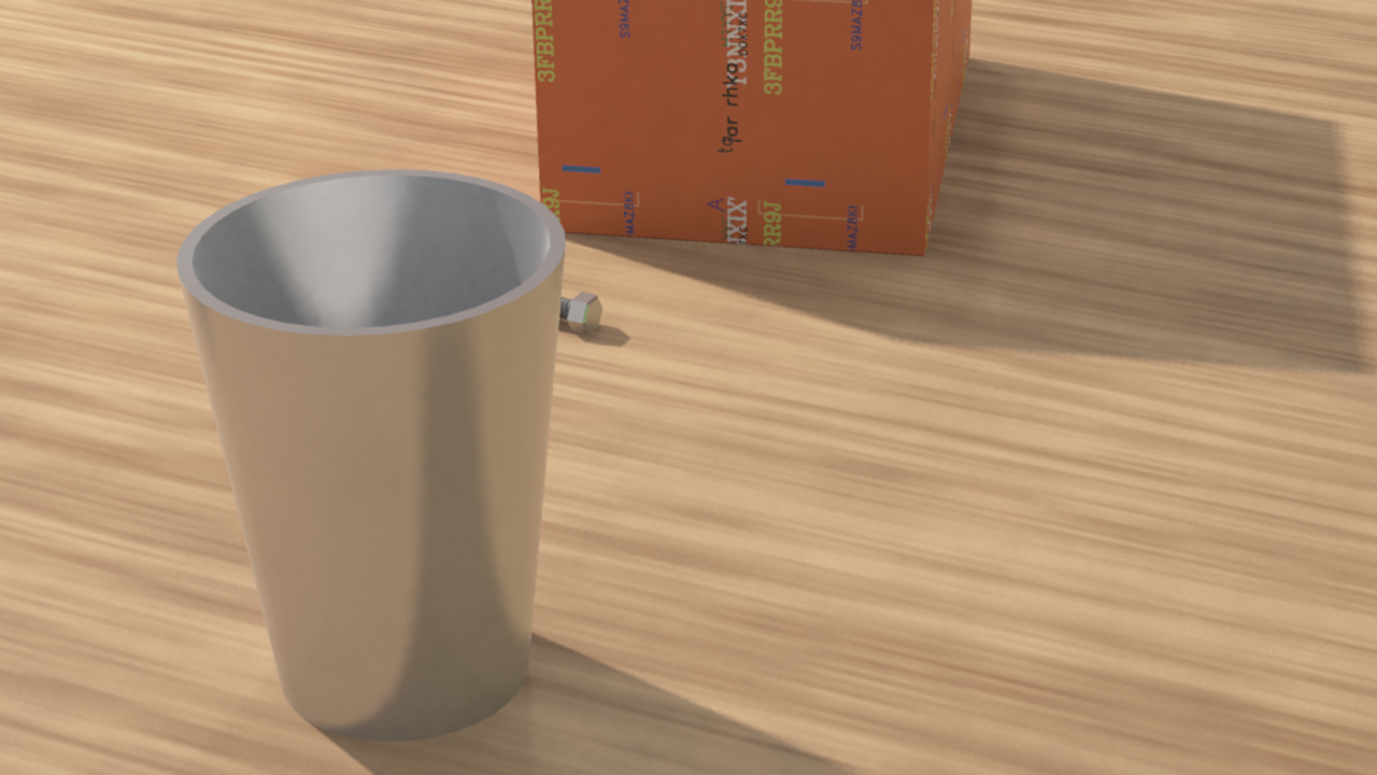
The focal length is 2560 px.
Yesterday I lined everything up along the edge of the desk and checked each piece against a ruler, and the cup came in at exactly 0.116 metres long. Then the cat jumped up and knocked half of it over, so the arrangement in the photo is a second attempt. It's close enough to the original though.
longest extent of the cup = 0.116 metres.
